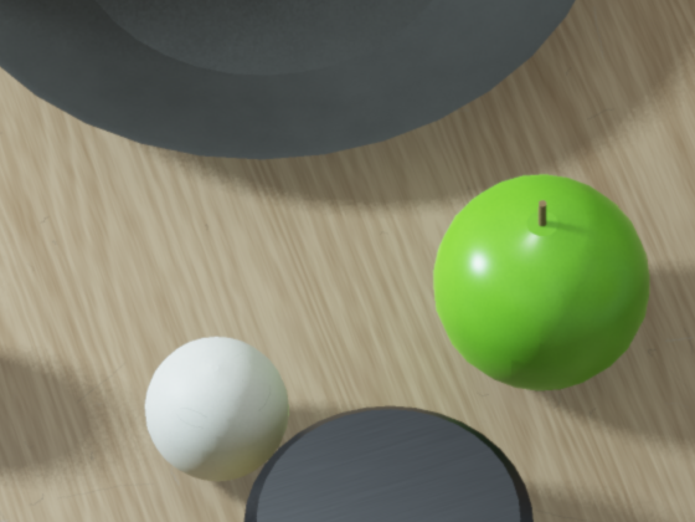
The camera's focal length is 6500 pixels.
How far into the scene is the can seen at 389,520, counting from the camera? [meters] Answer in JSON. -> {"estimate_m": 1.9}
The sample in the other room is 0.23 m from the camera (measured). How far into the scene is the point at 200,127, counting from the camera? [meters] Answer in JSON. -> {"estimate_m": 2}
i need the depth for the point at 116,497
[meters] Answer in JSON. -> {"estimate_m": 1.94}
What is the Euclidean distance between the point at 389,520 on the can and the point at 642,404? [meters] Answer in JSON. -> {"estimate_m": 0.11}
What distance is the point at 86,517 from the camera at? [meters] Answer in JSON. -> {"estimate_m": 1.94}
